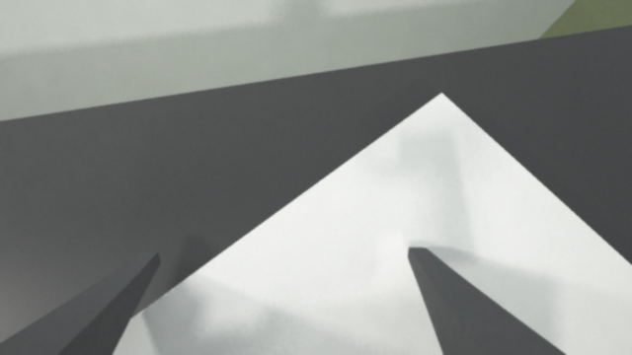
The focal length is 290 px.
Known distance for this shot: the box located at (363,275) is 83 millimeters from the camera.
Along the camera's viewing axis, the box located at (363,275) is 83 millimeters out.
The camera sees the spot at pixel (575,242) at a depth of 93 millimeters.
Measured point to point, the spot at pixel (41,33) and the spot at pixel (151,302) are 419 millimeters apart.
